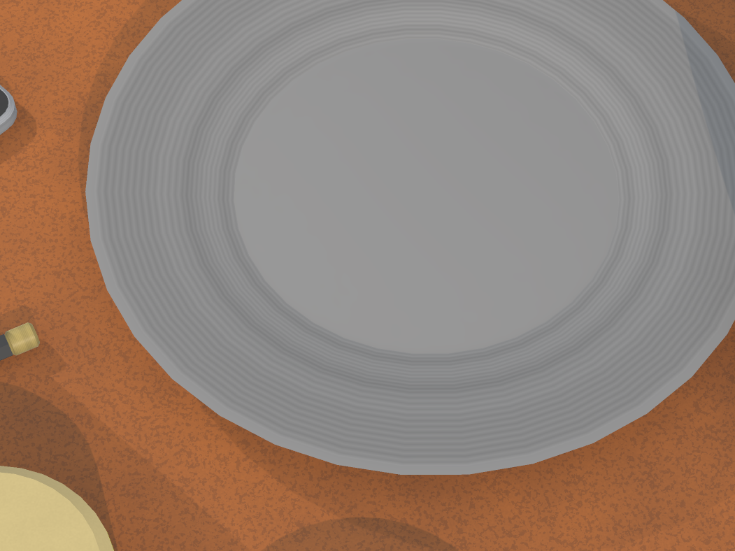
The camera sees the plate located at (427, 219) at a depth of 23.9 inches.
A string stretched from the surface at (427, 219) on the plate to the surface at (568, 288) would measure 2.3 inches.
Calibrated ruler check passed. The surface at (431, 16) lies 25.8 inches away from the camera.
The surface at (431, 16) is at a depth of 25.8 inches.
